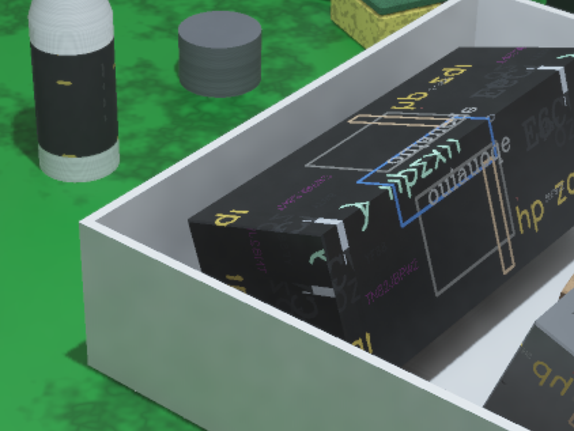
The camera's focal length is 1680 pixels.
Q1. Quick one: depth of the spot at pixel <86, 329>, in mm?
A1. 726 mm.

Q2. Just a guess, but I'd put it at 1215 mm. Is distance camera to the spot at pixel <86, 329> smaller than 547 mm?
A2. No.

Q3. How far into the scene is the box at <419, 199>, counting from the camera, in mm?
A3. 699 mm.

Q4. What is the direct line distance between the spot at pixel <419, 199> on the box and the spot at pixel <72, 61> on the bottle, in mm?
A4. 217 mm.

